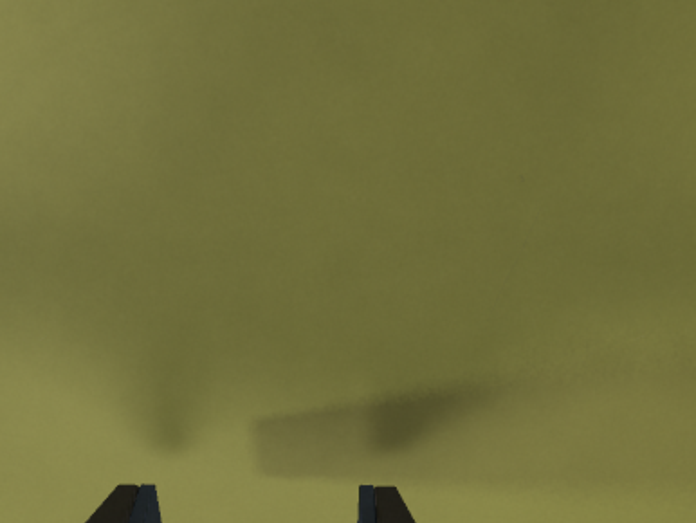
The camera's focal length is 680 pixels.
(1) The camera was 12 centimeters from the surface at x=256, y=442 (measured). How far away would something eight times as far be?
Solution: 96 centimeters
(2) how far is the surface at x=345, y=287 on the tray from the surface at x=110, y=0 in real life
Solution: 4.9 centimeters
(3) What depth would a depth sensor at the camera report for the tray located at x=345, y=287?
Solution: 10.5 centimeters
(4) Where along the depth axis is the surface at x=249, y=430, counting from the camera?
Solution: 11.8 centimeters
